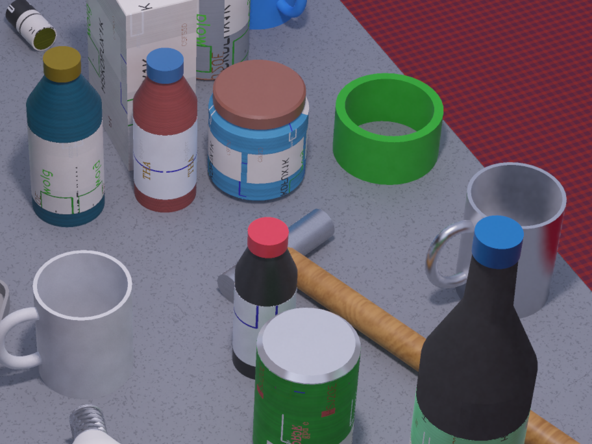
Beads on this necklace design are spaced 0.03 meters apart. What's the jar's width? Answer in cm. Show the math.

Depth ≈ 165.9 cm
Endpoints: (208, 129), (307, 131)
Span in pixels = √((307 - 208)² + (131 - 129)²) = 99 px
Focal length ≈ 2010 px
Real span = depth × span in pixels / focal length = 165.9 × 99 / 2010 = 8.2 cm
